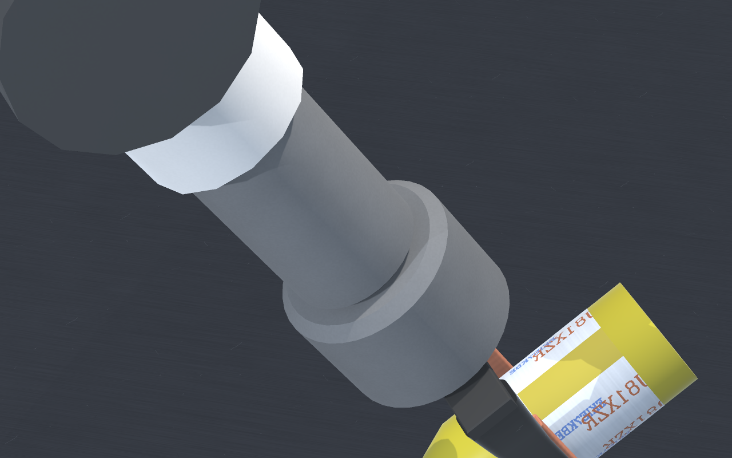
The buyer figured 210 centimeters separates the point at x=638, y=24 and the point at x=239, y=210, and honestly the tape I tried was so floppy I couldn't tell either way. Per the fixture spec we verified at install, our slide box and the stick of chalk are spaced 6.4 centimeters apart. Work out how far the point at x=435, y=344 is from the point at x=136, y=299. 137.8 centimeters
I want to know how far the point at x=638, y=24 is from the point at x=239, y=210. 182.8 centimeters
